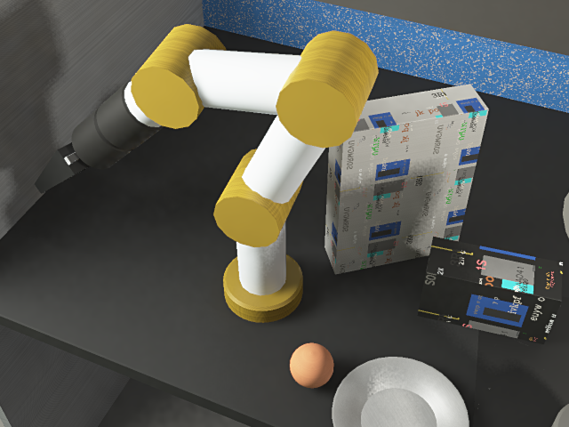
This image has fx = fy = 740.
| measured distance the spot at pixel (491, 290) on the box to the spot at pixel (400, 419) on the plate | 20 cm. |
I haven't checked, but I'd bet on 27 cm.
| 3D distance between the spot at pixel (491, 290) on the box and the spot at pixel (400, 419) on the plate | 20 cm. |
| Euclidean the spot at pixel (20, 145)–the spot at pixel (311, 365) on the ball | 57 cm. |
